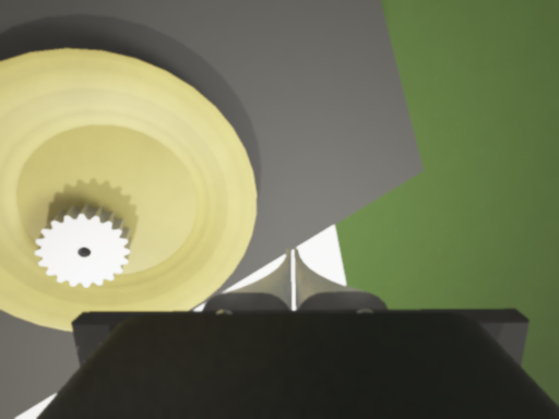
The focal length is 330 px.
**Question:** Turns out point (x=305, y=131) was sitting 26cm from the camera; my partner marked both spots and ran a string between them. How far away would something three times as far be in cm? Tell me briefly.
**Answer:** Going by the figure you gave, it's 78cm.

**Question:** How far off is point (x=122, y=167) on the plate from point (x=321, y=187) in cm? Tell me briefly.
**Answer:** 15.6cm

